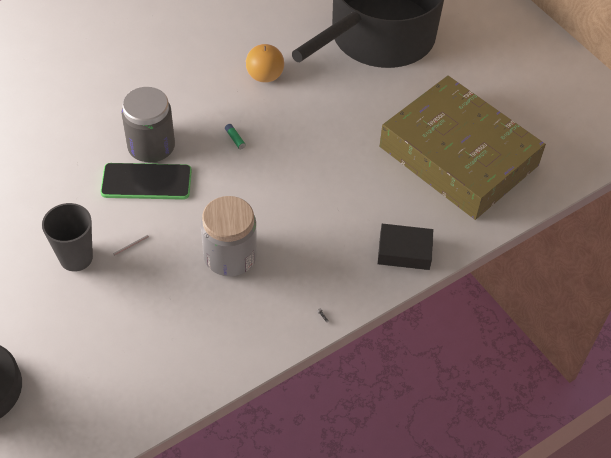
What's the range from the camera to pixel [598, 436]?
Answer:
1.42m
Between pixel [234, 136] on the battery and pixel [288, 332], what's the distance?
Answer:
0.38m
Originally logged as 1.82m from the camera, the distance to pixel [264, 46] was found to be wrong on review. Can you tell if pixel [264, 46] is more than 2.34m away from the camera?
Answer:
No
